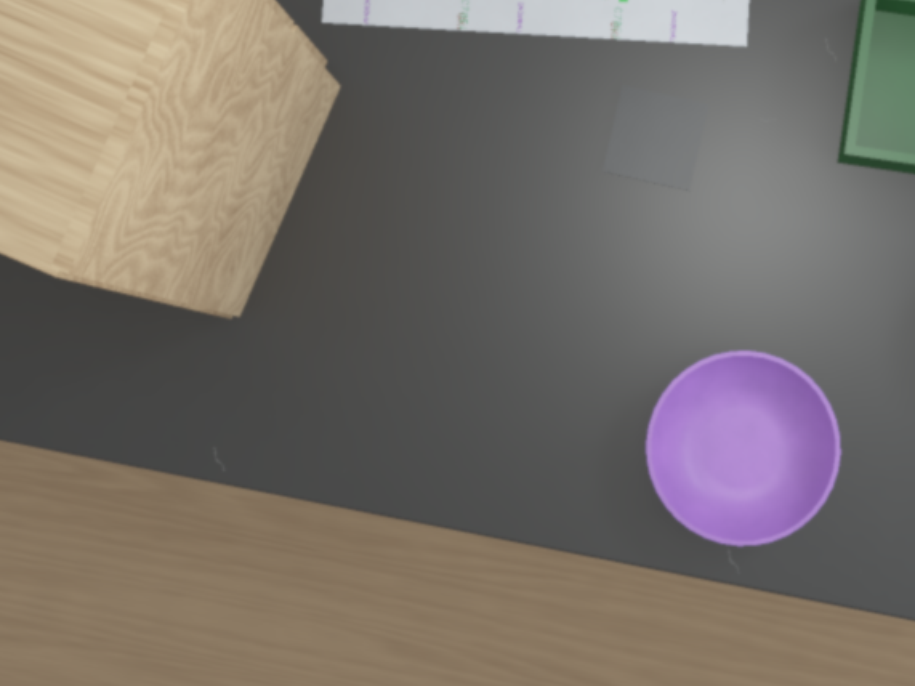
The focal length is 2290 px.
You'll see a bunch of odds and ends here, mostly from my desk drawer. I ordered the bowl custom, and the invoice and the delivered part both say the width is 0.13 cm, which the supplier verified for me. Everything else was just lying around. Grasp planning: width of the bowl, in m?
I think there's been a mix-up: it looks like 0.13 m, not 0.13 cm.
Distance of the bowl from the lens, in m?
about 1.57 m
